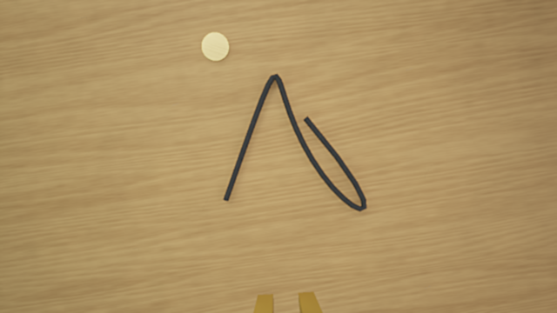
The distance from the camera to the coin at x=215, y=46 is 7.8 inches.
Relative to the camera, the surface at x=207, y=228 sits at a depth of 8.6 inches.
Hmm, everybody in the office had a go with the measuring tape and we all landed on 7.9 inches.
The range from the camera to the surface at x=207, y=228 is 7.9 inches.
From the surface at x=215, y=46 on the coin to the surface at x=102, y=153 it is 5 inches.
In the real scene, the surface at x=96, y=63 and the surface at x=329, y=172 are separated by 8.1 inches, point to point.
